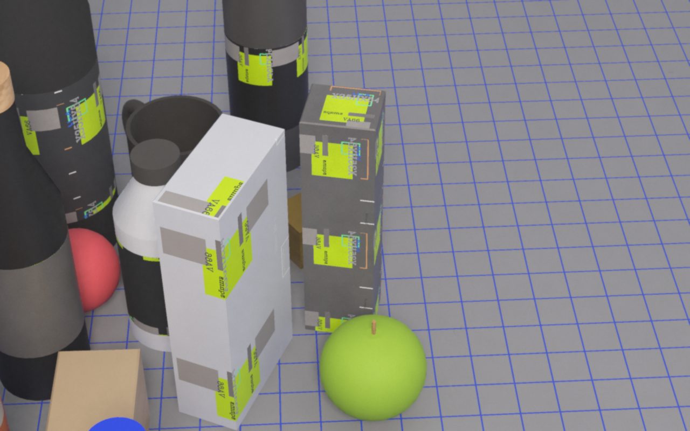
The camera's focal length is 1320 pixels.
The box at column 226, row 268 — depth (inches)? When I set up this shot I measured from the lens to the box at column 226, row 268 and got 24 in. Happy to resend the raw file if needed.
24 in
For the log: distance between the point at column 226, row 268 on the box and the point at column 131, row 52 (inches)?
15 in
